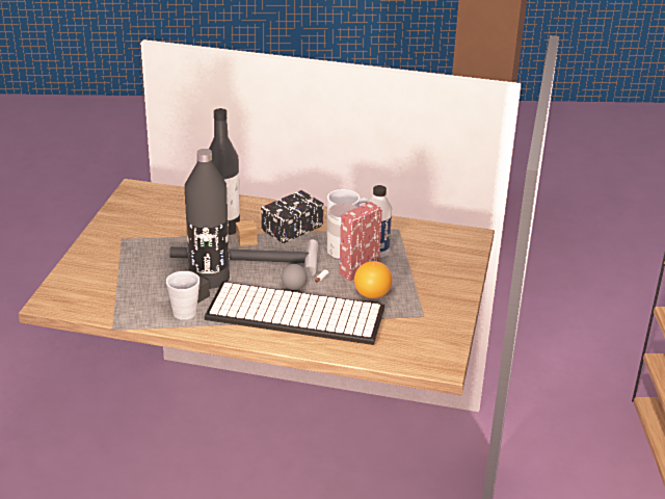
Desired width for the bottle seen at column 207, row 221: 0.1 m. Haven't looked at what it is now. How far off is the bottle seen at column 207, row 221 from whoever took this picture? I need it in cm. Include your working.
True size ≈ 8.4 cm
Opposite edges: (186, 219), (226, 217)
Apparent size = √((226 − 186)² + (219 − 217)²) = 40 px
Focal length ≈ 1120 px
Depth = focal length × true size / apparent size = 1120 × 8.4 / 40 = 235.2 cm
